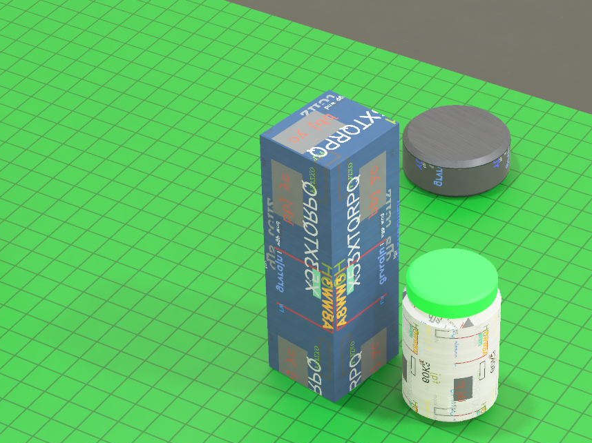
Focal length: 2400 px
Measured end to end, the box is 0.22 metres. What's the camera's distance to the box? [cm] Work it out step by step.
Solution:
Real size ≈ 22.0 cm (as stated)
Opposite edges: (329, 90), (329, 399)
Size in the image = 399 − 90 = 309 px
Distance from the camera = focal length × real size / size in the image = 2400 × 22.0 / 309 = 170.9 cm
